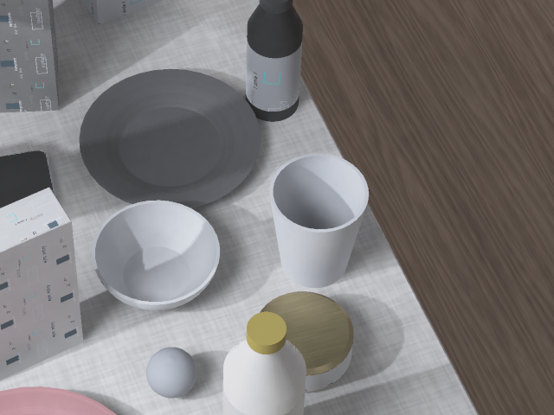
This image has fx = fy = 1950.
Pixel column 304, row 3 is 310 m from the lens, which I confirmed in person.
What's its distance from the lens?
That 310 m doesn't fit this picture. I'd estimate 311 cm.
